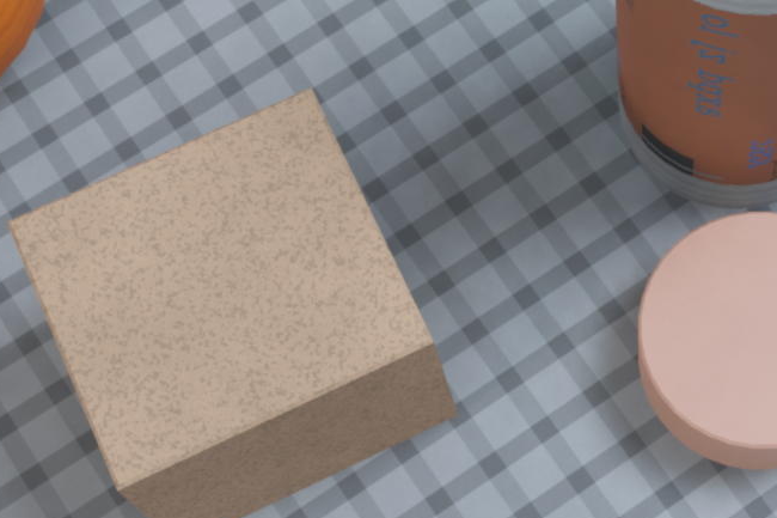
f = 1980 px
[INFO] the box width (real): 0.065 meters
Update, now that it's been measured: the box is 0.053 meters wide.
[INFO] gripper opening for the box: 0.053 meters
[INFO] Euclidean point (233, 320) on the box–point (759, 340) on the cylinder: 0.09 meters
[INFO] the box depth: 0.313 meters
